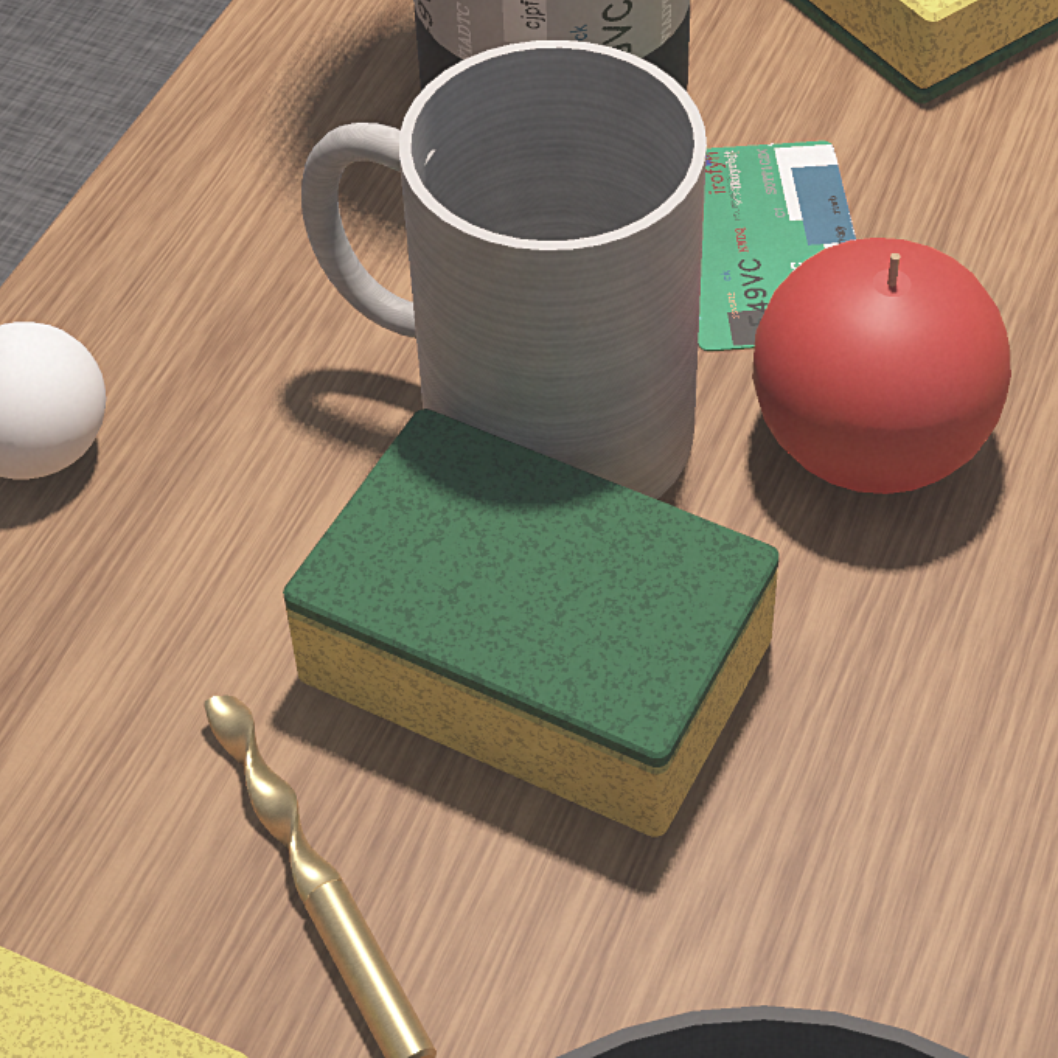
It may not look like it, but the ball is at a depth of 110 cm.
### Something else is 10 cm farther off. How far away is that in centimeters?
It works out to 120 cm.

